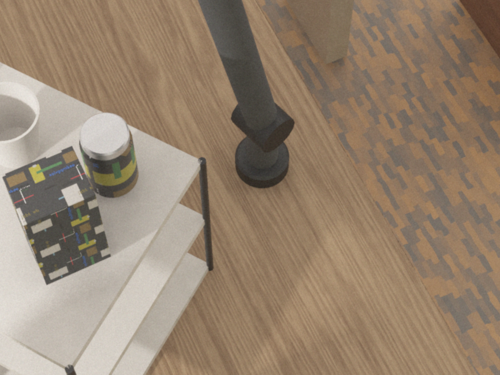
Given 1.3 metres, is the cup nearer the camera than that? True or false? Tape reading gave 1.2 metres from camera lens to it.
True
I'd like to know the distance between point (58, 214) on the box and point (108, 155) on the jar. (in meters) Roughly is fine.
0.1 metres
